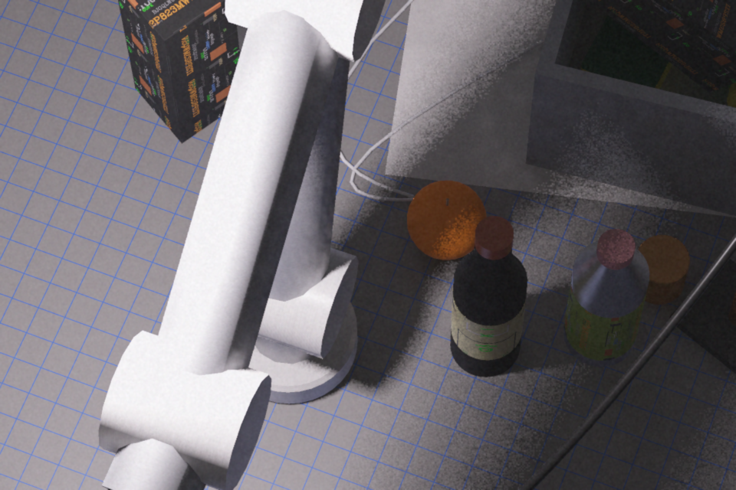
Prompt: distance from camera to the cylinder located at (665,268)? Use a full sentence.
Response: The range from the camera to the cylinder located at (665,268) is 7.3 ft.

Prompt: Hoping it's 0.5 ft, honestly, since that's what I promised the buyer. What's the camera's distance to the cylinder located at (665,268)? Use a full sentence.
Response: The cylinder located at (665,268) is at a depth of 7.3 ft.

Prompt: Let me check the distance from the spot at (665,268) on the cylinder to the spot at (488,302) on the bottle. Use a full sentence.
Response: As the crow flies, the spot at (665,268) on the cylinder to the spot at (488,302) on the bottle is 0.7 ft.

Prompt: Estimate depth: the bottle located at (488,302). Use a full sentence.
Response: The distance from the camera to the bottle located at (488,302) is 6.9 ft.

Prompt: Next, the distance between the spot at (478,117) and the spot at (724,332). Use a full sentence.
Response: A straight line from the spot at (478,117) to the spot at (724,332) would be 1 ft long.

